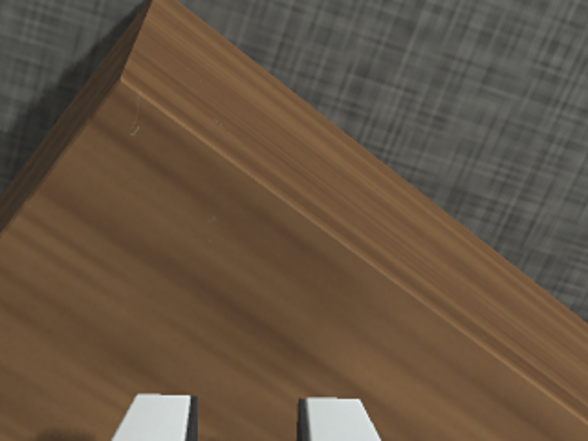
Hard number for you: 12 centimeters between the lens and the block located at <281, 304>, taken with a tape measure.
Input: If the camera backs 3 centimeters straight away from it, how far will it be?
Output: 15 centimeters
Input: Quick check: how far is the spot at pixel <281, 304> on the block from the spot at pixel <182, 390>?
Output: approximately 2.1 centimeters
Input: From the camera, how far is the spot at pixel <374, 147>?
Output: approximately 20.1 centimeters
